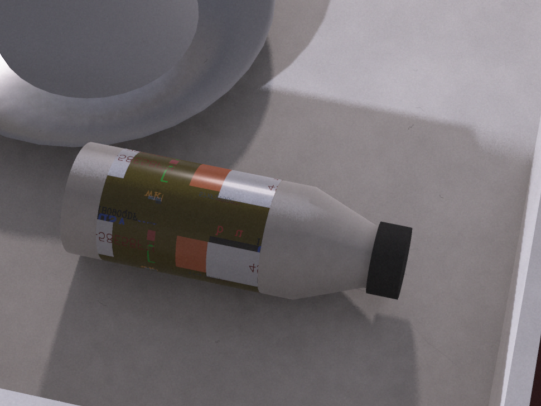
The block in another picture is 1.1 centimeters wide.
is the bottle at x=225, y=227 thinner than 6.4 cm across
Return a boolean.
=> true
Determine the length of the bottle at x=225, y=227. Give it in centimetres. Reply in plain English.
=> About 13.9 cm, I think.
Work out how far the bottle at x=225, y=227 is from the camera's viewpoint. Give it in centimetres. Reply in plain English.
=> 50.9 cm.
